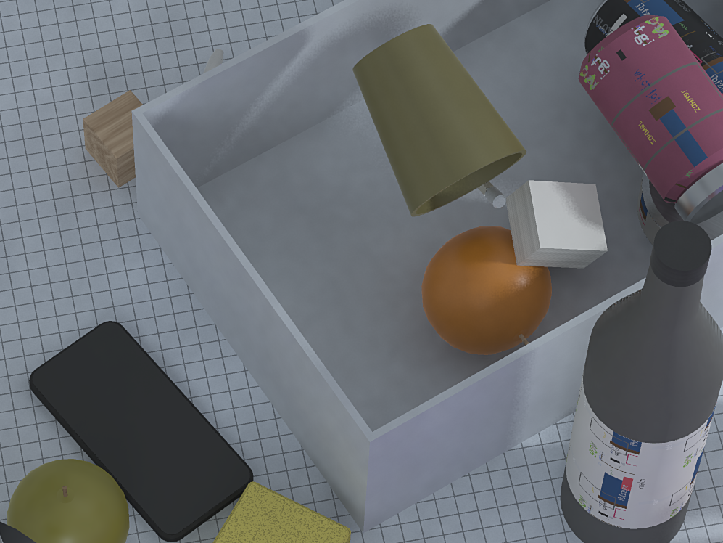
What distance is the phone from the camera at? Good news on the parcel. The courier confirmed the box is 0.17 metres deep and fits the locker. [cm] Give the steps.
Actual span ≈ 7.0 cm
Endpoints: (99, 466), (183, 392)
Span in the image = √((183 − 99)² + (466 − 392)²) = 112 px
Focal length ≈ 3220 px
Depth = focal length × actual span / span in the image = 3220 × 7.0 / 112 = 201.2 cm
